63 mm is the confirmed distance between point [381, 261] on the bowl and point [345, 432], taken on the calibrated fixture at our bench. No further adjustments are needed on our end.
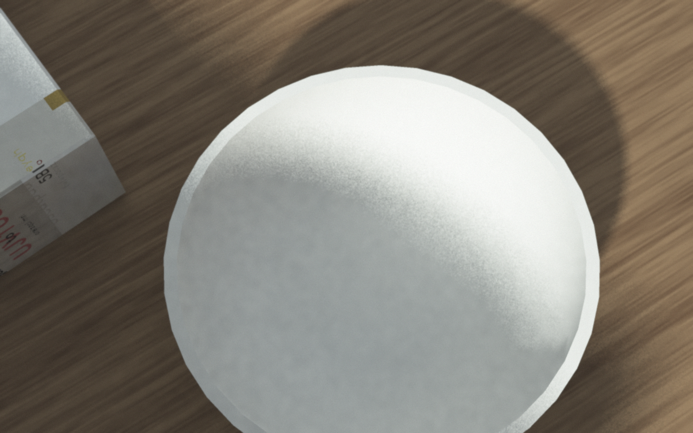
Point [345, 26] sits 422 mm from the camera.
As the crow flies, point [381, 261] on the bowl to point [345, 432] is 63 mm.
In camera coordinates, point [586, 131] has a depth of 405 mm.
